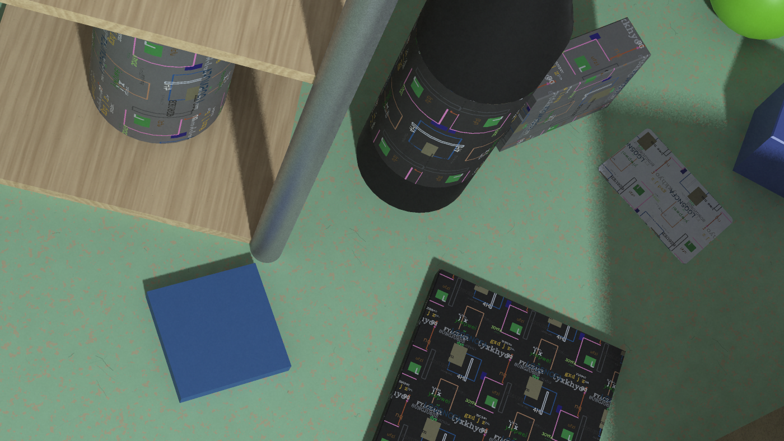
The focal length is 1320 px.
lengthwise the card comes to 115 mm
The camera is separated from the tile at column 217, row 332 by 1032 mm.
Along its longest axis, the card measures 115 mm.
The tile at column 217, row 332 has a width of 91 mm.
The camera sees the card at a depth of 1195 mm.
